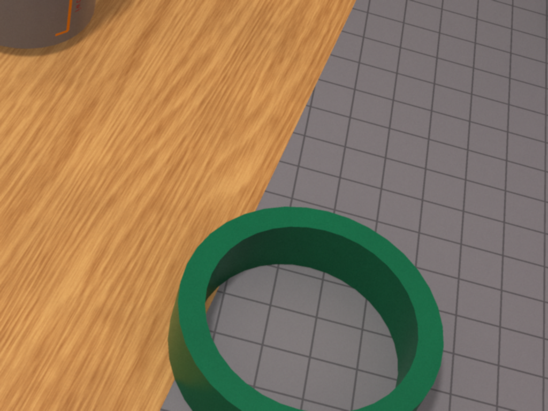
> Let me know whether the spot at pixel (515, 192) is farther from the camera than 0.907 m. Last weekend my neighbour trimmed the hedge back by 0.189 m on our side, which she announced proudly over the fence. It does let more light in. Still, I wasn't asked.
No.
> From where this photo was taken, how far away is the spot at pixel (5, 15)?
The spot at pixel (5, 15) has a depth from the camera of 0.453 m.
